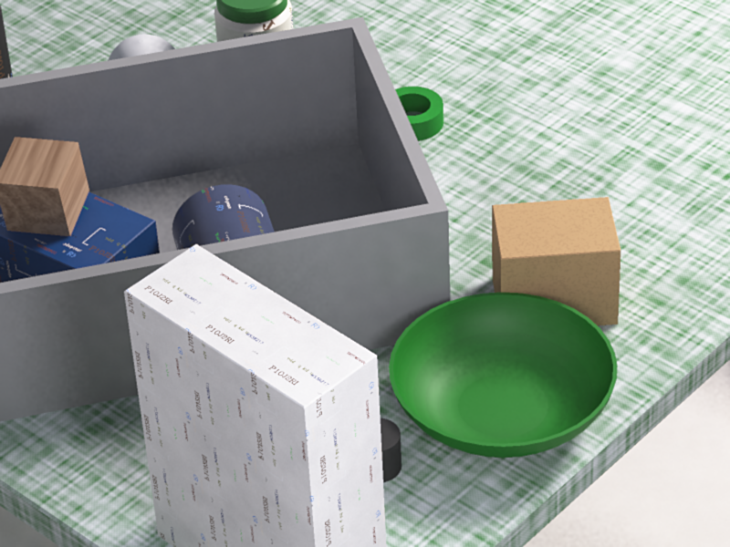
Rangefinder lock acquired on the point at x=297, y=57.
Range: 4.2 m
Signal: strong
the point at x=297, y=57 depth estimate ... 4.2 m
